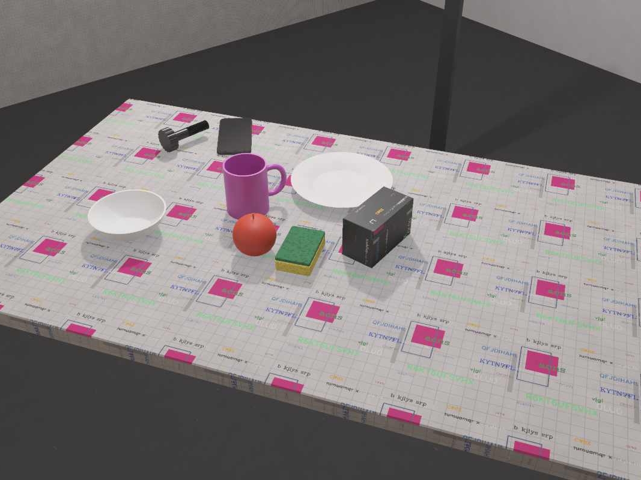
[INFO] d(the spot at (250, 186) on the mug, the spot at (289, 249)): 6 inches
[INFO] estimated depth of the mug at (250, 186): 47 inches
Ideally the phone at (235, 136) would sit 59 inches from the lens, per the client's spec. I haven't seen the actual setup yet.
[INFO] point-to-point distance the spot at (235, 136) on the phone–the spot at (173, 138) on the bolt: 5 inches
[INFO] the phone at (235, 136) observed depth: 57 inches
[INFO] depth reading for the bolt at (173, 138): 54 inches
